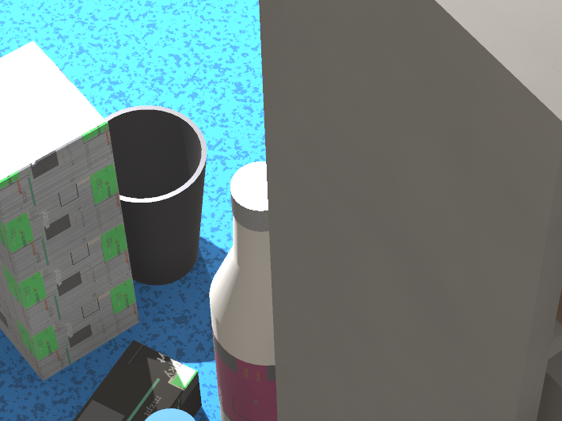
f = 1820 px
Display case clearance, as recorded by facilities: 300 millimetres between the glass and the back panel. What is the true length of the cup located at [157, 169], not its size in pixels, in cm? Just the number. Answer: 11.2
